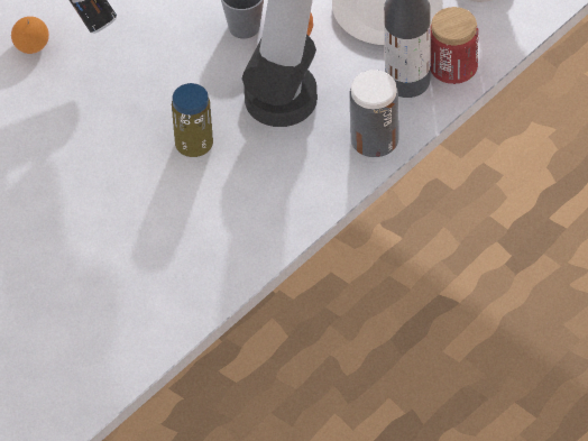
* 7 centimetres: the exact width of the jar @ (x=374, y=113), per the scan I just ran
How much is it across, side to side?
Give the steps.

True size: about 7.0 cm, as given
No estimate is needed, so the answer is 7.0 cm.
